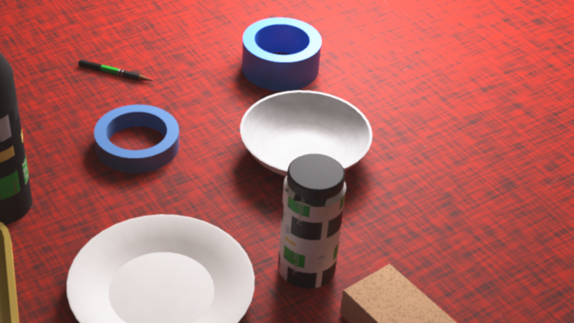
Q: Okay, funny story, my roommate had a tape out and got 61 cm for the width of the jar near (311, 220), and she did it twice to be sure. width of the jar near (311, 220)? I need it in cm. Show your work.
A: 61 cm can't be right, so I'll go by the picture.
Depth: about 102.5 cm
Edge pixels: (281, 218), (340, 222)
Size in the image = sqrt((340 - 281)^2 + (222 - 218)^2) = 59 px
Focal length: about 1000 px
Physical size = depth * size in the image / focal length = 102.5 * 59 / 1000 = 6.0 cm
